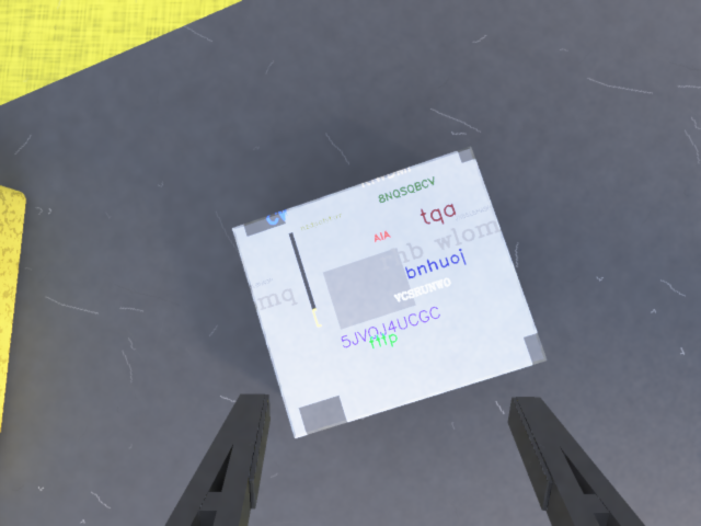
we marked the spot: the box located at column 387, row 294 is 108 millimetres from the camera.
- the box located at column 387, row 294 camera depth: 108 millimetres
